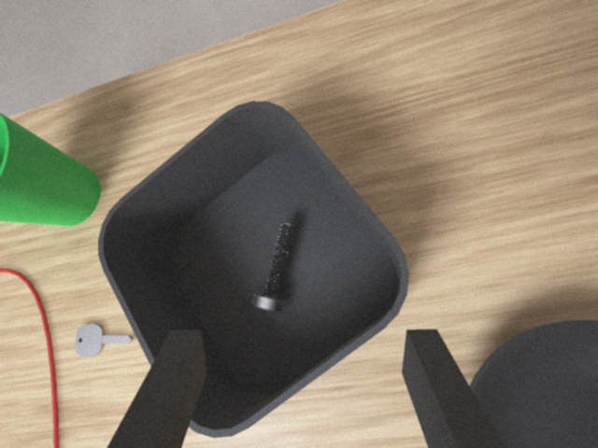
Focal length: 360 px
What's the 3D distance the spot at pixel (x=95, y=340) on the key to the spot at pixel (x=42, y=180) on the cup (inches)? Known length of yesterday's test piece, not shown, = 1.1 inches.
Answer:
roughly 5.4 inches
